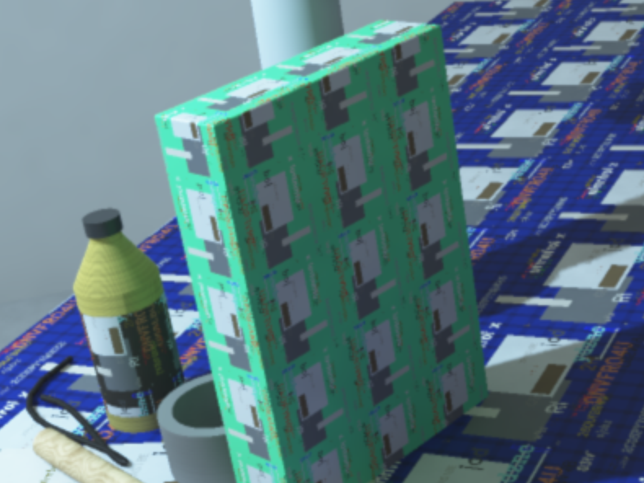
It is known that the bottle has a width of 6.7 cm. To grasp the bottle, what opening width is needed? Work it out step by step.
Actual size = 6.7 cm (from the question)
Answer: 6.7 cm
